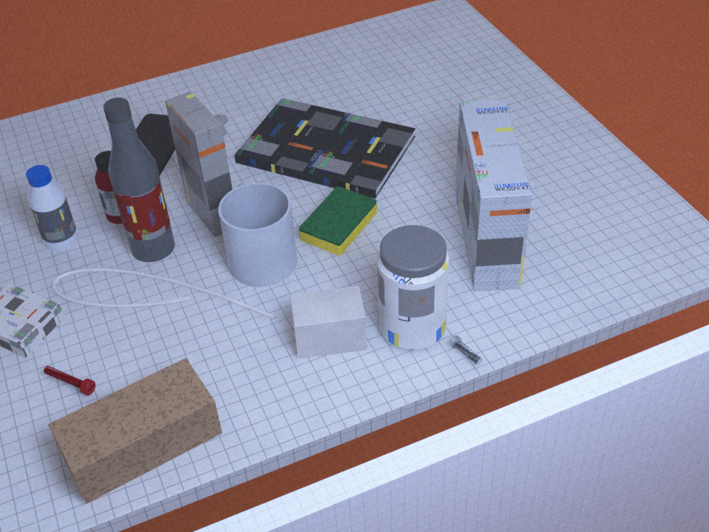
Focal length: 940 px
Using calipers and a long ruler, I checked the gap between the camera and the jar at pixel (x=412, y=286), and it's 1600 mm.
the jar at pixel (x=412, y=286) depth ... 1600 mm
